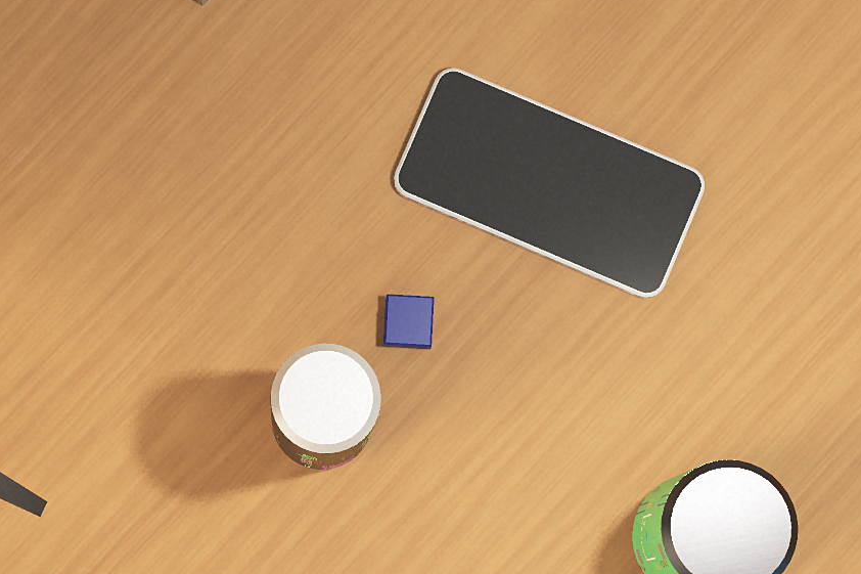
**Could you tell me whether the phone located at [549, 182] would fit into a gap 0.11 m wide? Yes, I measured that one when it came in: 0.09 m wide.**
yes

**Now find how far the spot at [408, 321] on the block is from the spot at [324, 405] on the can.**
0.17 m

